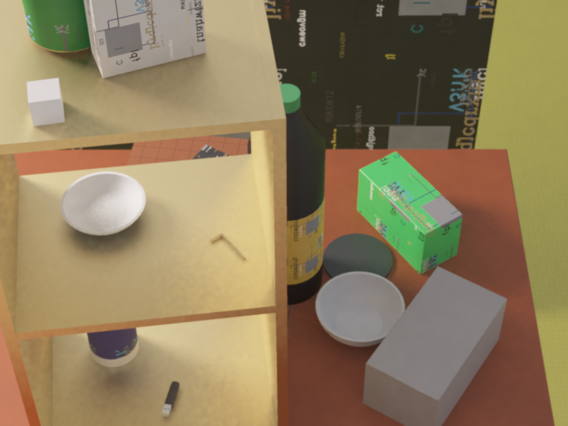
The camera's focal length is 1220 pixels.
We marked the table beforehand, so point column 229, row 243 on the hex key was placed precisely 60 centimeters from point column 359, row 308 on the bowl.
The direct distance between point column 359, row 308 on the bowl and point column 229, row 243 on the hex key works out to 60 centimeters.
